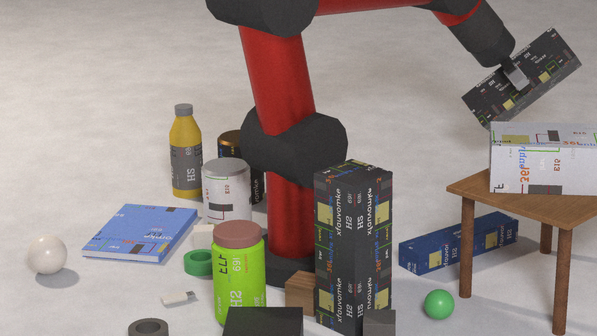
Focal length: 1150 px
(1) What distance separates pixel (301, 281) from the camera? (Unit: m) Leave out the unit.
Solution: 1.52
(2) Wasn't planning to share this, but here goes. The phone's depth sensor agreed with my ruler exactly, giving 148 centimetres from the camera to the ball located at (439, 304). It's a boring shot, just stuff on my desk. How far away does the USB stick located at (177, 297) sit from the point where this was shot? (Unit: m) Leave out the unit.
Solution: 1.56
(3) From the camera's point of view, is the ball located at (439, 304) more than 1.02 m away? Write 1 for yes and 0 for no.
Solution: 1
